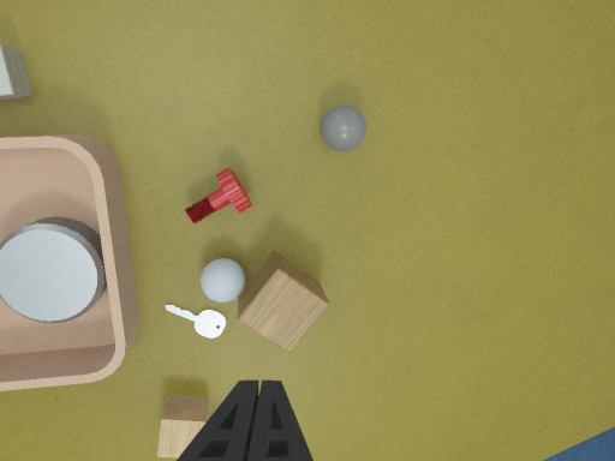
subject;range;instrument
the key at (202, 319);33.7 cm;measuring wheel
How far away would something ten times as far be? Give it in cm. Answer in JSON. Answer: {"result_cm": 337}
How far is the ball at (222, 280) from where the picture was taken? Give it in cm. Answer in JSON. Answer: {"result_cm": 30.4}
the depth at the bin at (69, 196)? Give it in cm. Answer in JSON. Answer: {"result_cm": 30.4}
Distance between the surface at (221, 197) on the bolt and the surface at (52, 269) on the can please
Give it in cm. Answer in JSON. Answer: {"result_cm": 11.6}
